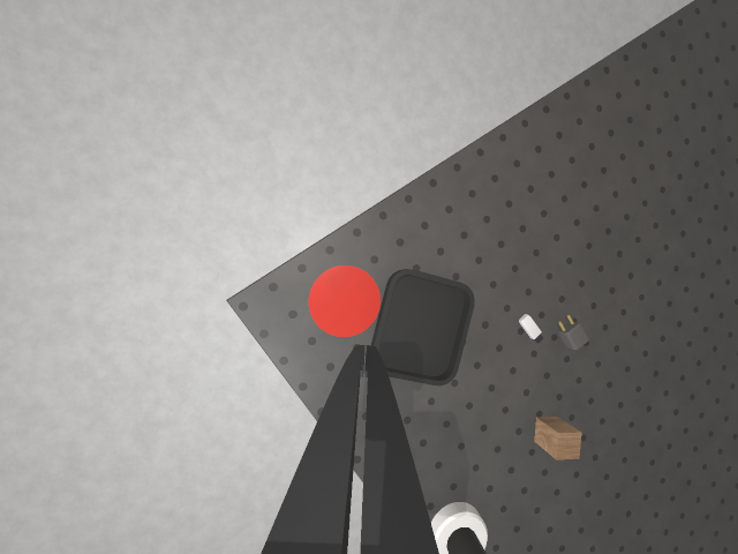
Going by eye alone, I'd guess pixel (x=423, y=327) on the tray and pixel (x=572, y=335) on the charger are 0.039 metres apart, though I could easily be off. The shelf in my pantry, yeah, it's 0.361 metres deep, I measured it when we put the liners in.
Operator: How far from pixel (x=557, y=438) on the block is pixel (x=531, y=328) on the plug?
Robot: 0.165 metres
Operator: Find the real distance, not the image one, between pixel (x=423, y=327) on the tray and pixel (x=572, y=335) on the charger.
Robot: 0.245 metres
